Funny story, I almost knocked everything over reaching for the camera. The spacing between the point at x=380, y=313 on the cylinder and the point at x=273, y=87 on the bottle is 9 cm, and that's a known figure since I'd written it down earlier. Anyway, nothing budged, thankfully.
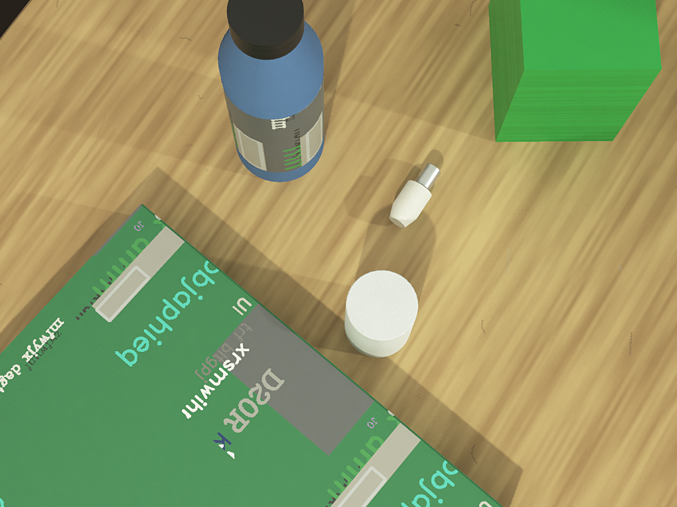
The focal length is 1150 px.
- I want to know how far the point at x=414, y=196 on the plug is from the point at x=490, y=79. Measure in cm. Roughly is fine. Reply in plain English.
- Straight line: 6 cm.
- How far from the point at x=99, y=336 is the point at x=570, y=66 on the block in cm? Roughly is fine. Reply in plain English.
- Straight line: 19 cm.
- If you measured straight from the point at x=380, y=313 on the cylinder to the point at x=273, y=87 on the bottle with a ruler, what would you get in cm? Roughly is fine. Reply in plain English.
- I get 9 cm.
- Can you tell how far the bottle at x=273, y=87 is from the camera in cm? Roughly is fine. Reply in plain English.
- It's 37 cm away.
